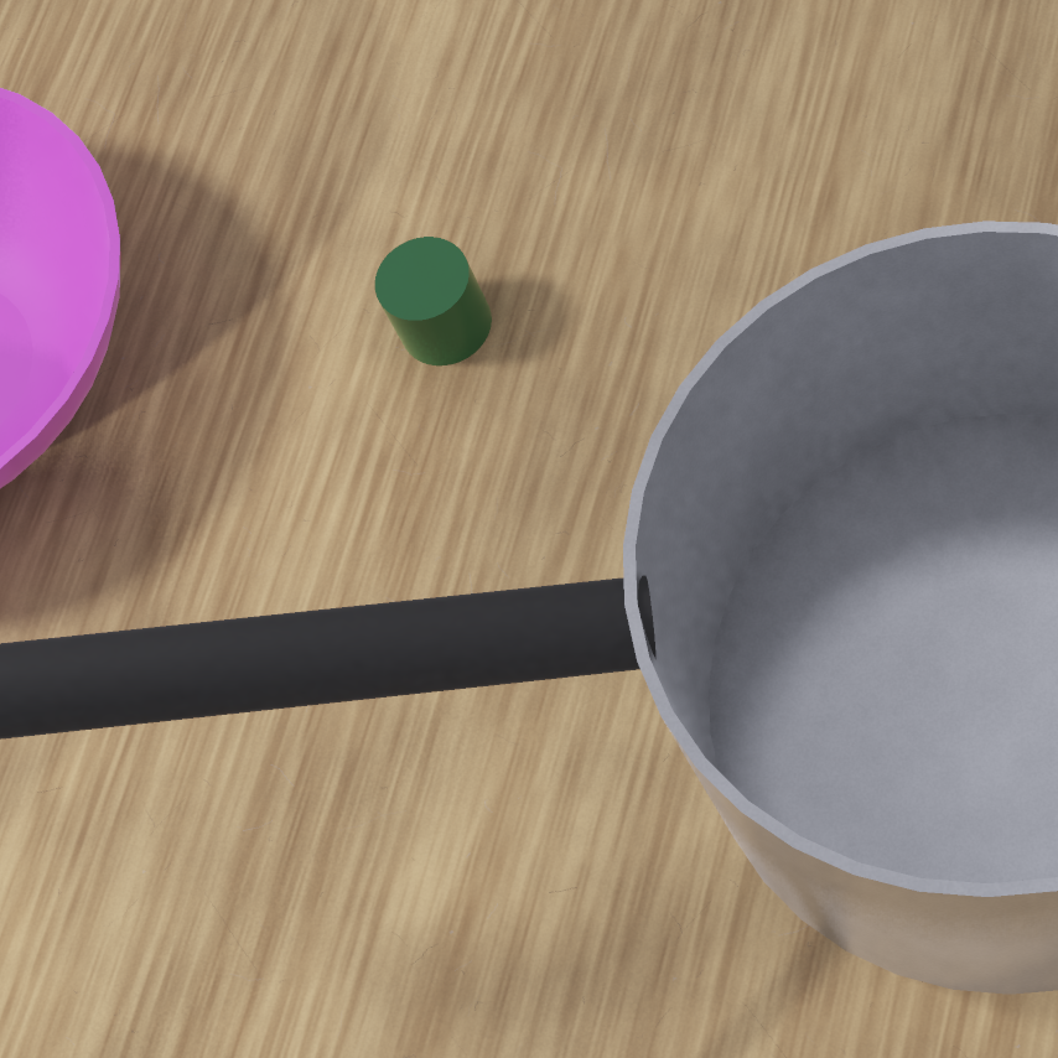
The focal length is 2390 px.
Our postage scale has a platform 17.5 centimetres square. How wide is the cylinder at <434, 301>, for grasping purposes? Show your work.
Distance from the camera ≈ 68.0 cm
Endpoints: (391, 322), (476, 280)
Span in pixels = √((476 - 391)² + (322 - 280)²) = 95 px
True span = distance from the camera × span in pixels / focal length = 68.0 × 95 / 2390 = 2.7 cm
